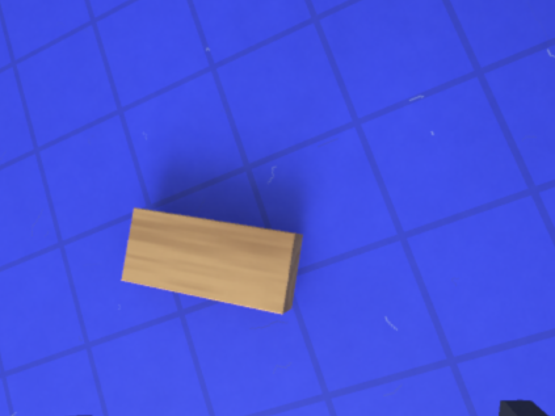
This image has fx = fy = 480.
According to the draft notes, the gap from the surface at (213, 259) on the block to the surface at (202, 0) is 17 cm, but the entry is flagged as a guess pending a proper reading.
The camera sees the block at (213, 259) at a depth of 18.1 cm.
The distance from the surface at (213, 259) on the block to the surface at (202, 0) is 11.7 cm.
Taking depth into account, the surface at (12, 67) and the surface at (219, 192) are 12.9 cm apart.
